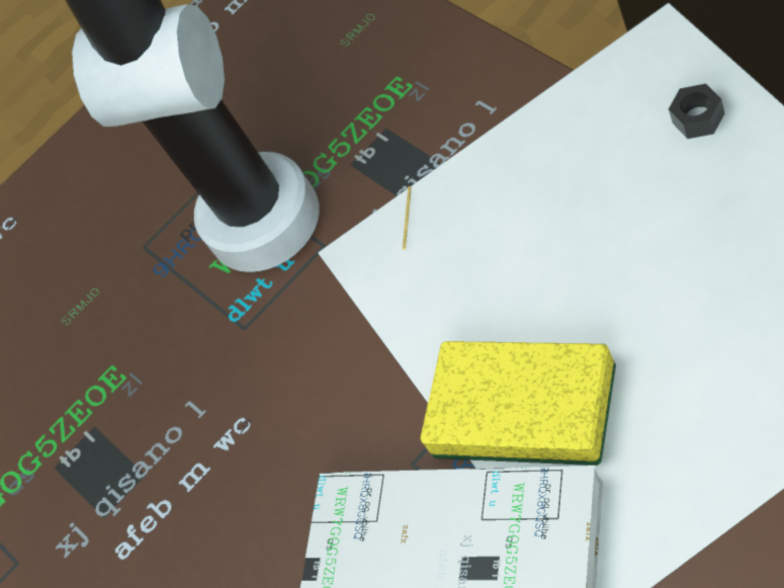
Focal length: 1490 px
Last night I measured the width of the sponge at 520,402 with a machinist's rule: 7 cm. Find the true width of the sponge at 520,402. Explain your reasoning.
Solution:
True size ~ 7.0 cm (your figure)
Answer: 7.0 cm
